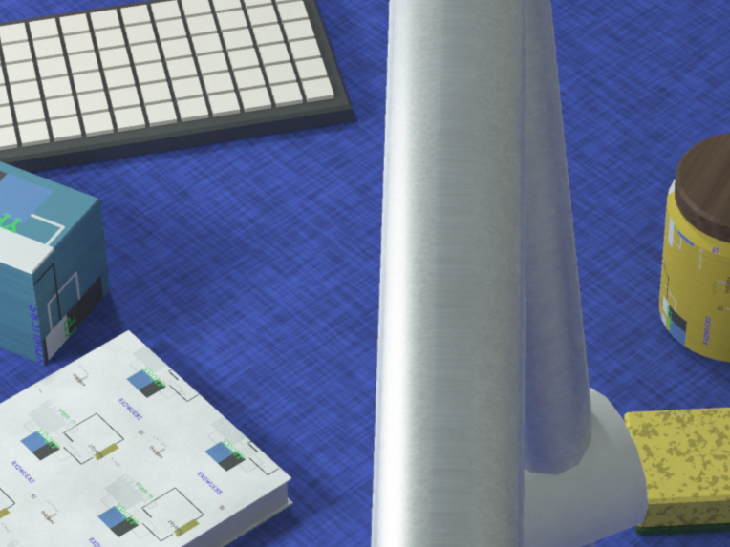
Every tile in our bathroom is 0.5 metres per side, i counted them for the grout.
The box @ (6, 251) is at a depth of 1.5 metres.
